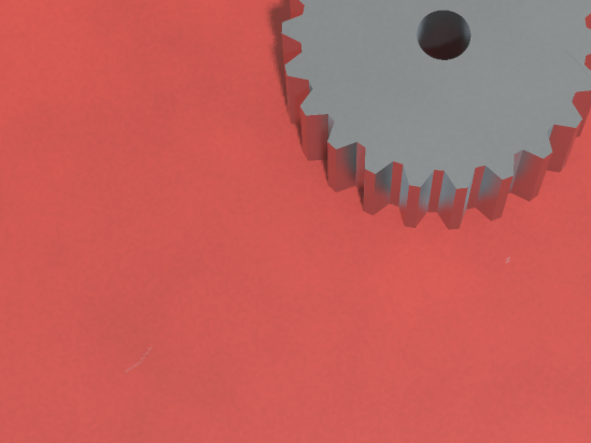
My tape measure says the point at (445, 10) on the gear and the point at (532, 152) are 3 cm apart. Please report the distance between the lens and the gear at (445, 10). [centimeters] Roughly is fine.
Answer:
32
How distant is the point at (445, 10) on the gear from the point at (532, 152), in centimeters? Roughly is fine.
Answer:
3
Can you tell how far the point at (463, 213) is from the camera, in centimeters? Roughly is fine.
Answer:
33
